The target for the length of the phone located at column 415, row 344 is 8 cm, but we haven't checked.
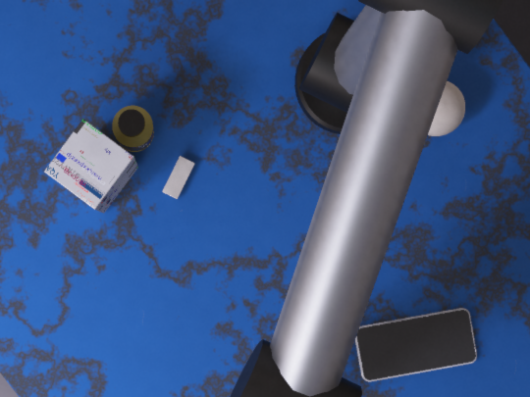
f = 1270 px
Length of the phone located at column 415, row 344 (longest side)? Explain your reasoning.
Depth: about 153.7 cm
Endpoints: (358, 355), (472, 334)
Size in the image = sqrt((472 - 358)^2 + (355 - 334)^2) = 116 px
True size = depth * size in the image / focal length = 153.7 * 116 / 1270 = 14.0 cm
